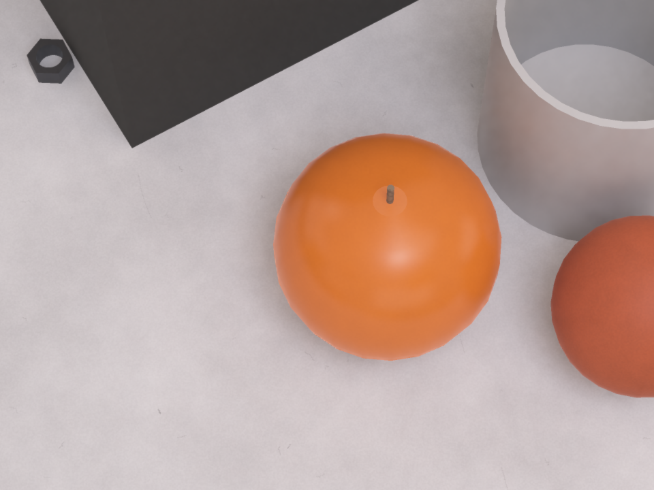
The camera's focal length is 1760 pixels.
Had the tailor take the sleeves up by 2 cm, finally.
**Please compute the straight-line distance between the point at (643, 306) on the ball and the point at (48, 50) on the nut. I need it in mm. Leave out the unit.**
271

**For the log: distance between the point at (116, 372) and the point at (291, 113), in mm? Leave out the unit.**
129

